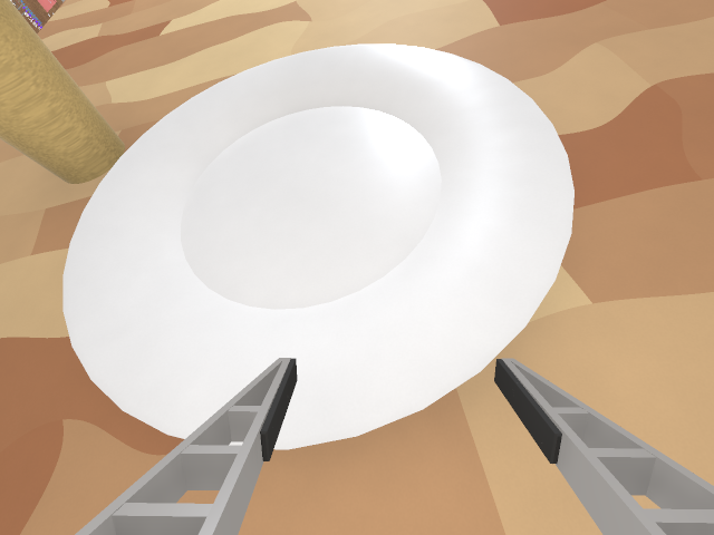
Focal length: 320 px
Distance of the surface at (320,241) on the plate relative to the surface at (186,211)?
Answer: 0.088 m
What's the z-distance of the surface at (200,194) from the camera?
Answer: 0.19 m
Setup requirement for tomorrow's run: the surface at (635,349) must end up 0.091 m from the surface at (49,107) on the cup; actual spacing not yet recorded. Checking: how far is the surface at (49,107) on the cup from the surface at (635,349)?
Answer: 0.314 m
